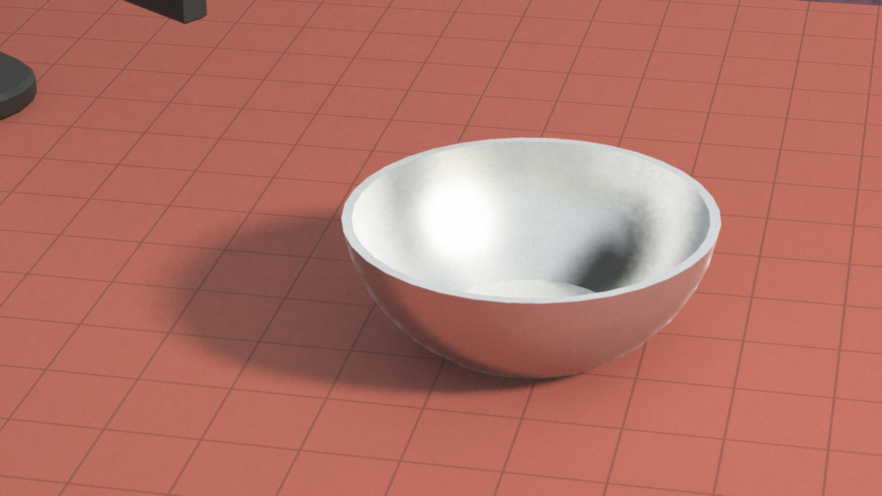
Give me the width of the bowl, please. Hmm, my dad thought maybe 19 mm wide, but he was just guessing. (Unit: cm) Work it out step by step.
Depth ≈ 61.2 cm
Endpoints: (351, 258), (710, 258)
Span in pixels = 710 - 351 = 359 px
Focal length ≈ 2210 px
True span = depth · span in pixels / focal length = 61.2 · 359 / 2210 = 9.9 cm
